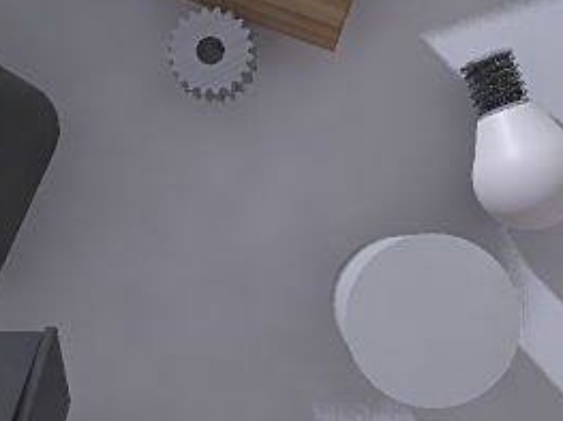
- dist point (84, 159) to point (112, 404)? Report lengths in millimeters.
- Roughly 64 millimeters in a straight line.
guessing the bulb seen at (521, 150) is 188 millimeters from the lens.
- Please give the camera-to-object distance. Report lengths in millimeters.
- Roughly 203 millimeters from the viewpoint.
